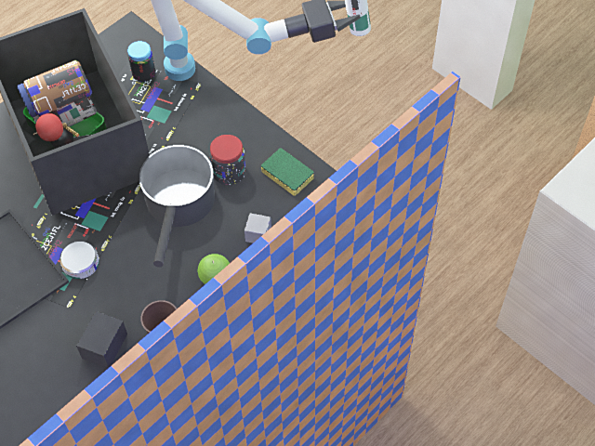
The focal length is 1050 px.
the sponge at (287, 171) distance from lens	2.51 m.
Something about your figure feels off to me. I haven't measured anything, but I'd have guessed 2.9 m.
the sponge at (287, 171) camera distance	2.51 m.
